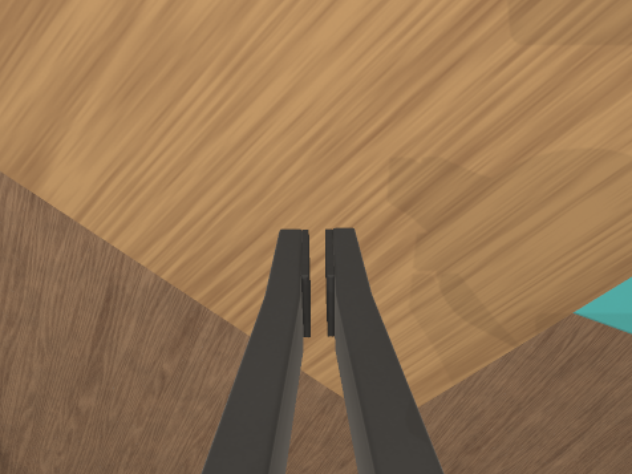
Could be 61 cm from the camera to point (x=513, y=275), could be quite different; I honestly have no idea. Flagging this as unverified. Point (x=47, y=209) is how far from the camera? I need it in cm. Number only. 103.8
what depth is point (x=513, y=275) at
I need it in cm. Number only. 24.2
